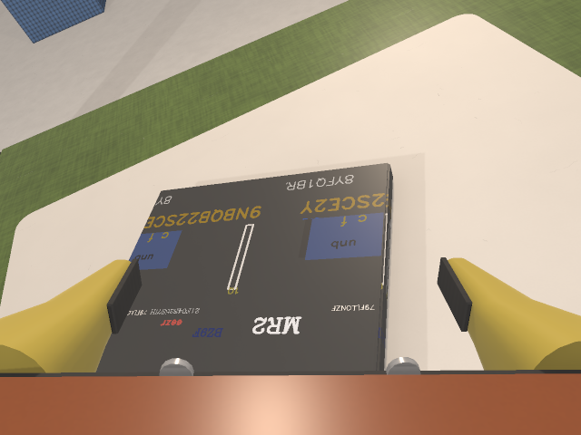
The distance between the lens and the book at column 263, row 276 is 9in.
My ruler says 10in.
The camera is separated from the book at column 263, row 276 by 10in.
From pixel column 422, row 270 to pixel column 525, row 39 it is 8in.
